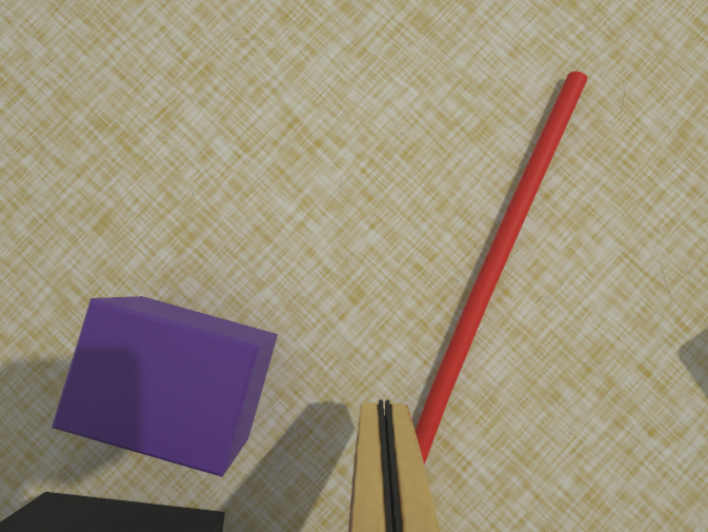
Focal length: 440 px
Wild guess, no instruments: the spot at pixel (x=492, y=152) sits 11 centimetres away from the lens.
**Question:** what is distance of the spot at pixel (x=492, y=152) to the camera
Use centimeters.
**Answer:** around 15.3 centimetres

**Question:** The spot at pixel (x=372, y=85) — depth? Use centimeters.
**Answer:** around 15.4 centimetres

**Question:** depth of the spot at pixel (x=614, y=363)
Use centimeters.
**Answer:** around 15 centimetres

